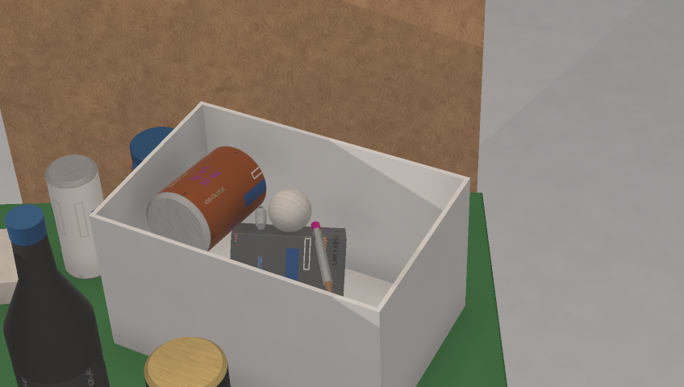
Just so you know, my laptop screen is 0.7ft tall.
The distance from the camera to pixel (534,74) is 10.4ft.
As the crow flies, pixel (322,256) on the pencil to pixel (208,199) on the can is 0.4ft.
